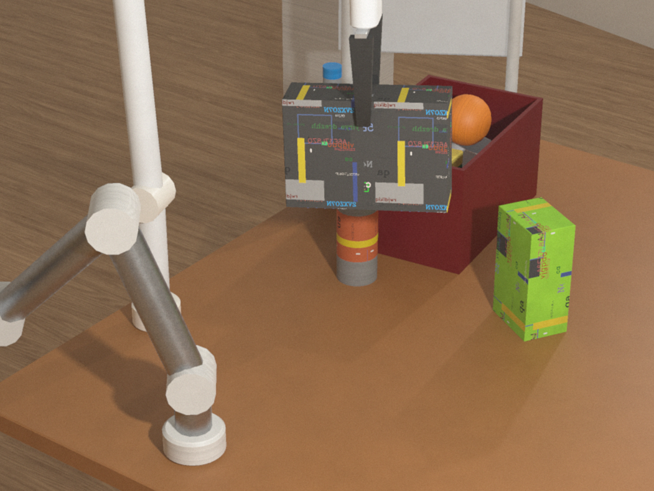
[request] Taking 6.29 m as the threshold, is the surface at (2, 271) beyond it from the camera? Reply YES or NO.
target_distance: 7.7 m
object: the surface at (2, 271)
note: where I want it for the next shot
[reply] NO
